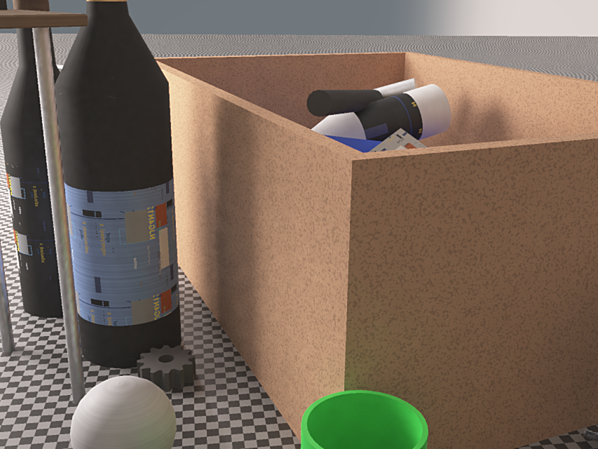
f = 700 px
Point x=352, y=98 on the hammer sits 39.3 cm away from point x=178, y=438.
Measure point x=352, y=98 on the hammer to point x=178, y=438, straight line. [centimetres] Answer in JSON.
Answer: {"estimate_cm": 39.3}
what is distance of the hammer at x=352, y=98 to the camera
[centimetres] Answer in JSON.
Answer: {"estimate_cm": 73.1}
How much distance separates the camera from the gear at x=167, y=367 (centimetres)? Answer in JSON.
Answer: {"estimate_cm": 56.2}
